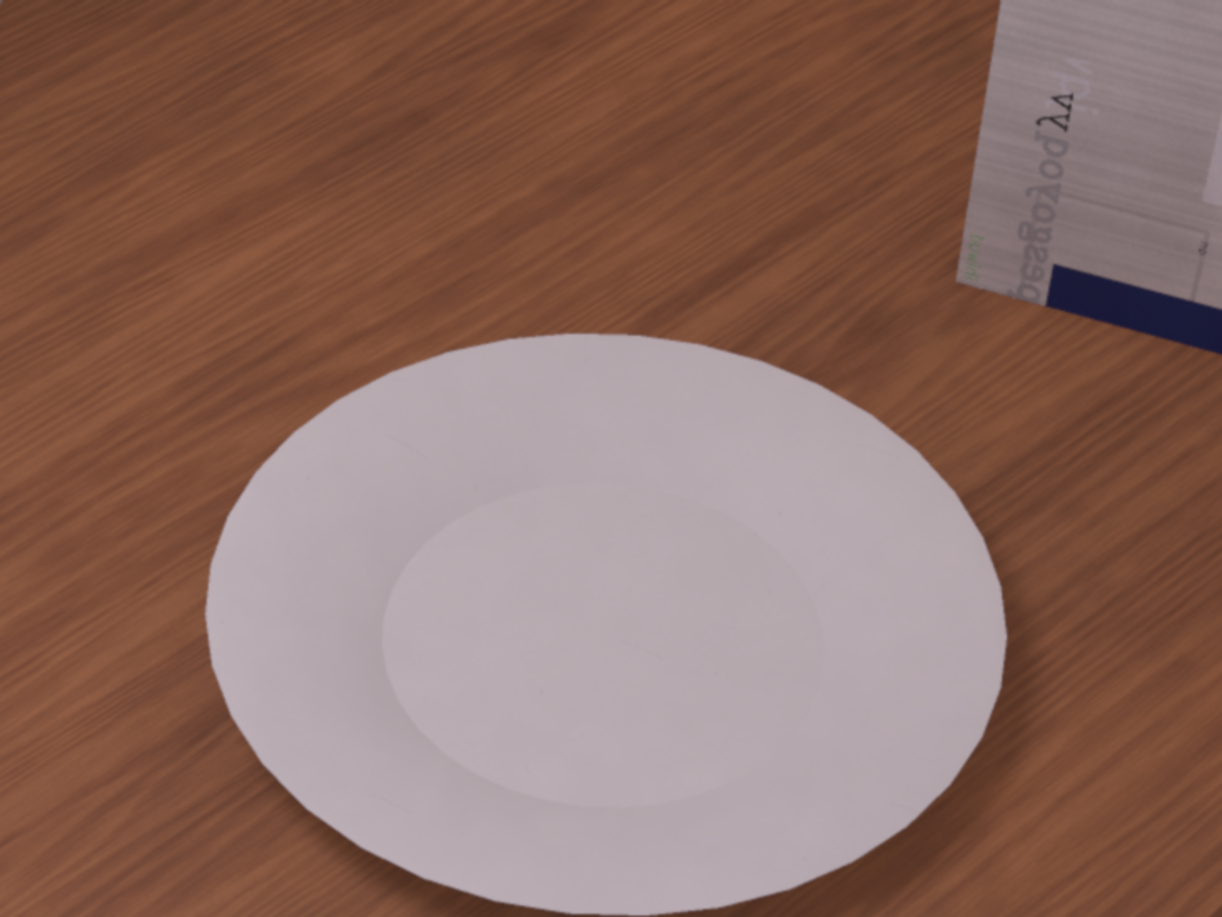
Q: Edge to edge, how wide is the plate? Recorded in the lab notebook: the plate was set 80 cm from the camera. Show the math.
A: Depth = 80.0 cm (your figure)
Edges: (206, 610), (1005, 638)
Apparent span = √((1005 − 206)² + (638 − 610)²) = 799 px
Focal length ≈ 3290 px
True span = depth × apparent span / focal length = 80.0 × 799 / 3290 = 19.4 cm
